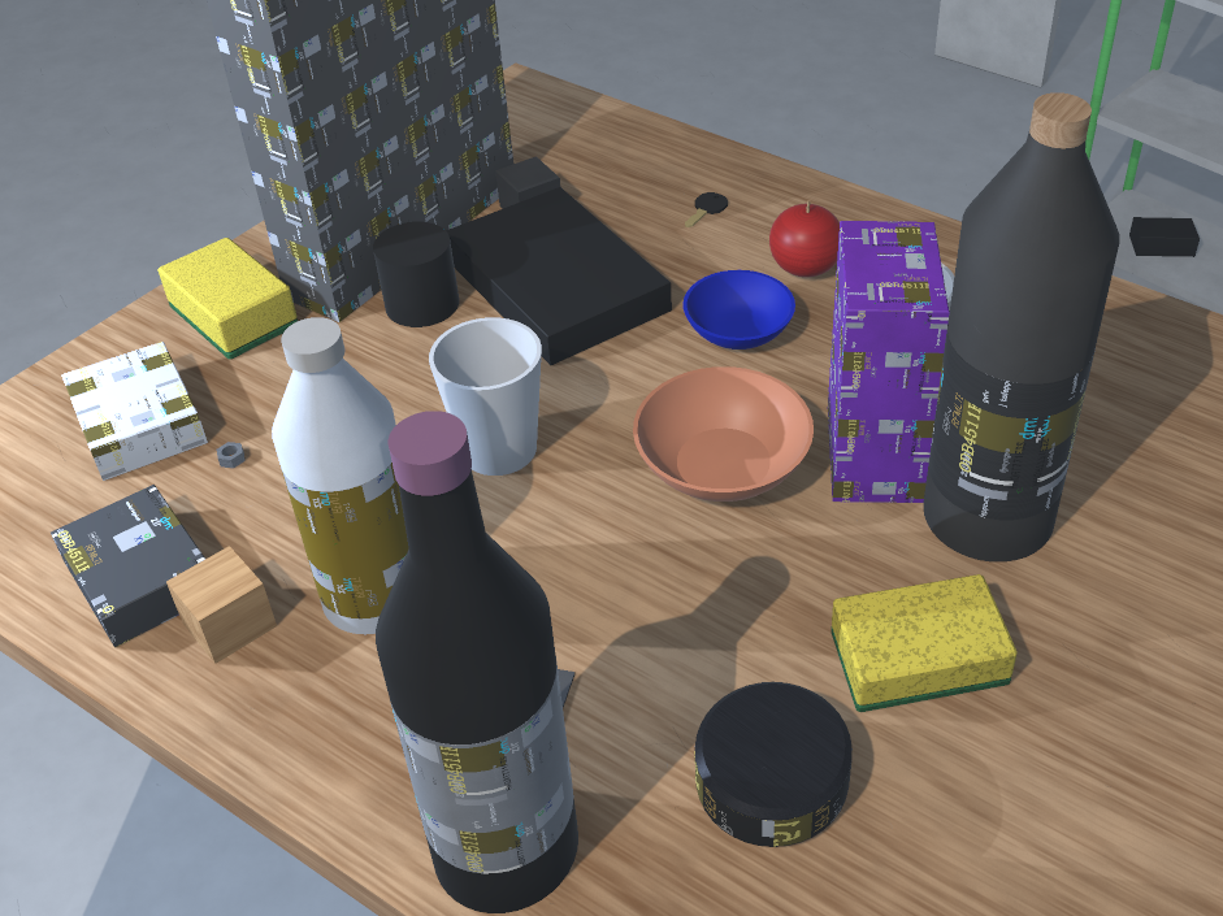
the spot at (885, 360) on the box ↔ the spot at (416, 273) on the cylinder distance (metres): 0.383
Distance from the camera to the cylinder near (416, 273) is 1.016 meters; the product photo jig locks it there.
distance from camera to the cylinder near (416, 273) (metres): 1.016
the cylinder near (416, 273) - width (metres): 0.055
